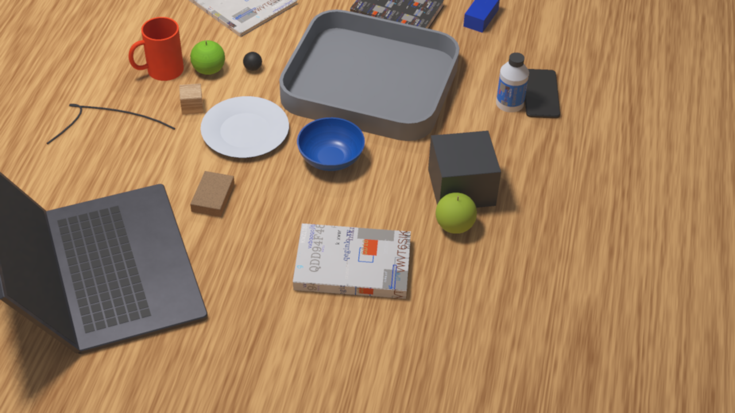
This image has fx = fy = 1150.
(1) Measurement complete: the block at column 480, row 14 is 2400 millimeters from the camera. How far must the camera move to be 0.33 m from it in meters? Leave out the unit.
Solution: 2.07
